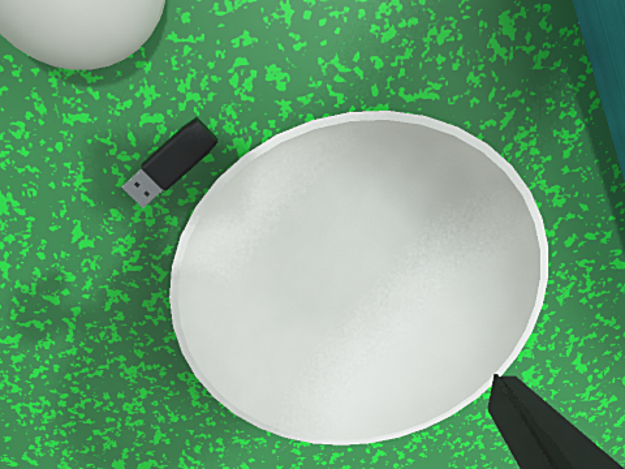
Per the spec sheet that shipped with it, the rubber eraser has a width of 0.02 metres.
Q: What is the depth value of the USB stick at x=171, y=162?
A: about 0.212 metres
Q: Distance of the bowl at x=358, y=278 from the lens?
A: about 0.248 metres
